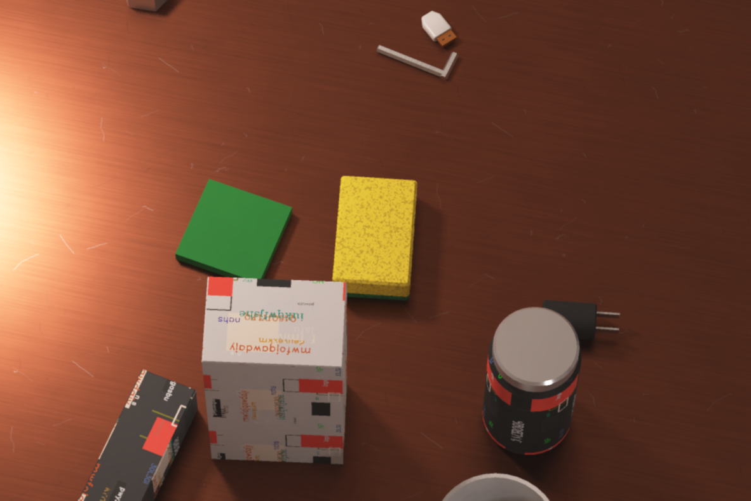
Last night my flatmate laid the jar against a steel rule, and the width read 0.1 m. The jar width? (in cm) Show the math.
Actual span: about 10.0 cm (given)
No estimate is needed, so the answer is 10.0 cm.
